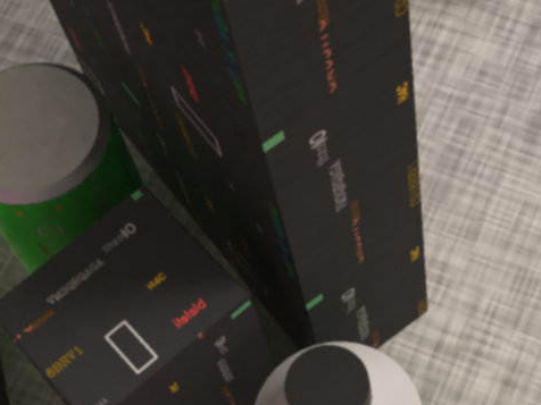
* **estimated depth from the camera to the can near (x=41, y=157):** 58.1 centimetres
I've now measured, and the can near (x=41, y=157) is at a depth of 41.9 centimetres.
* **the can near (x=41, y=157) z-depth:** 41.9 centimetres
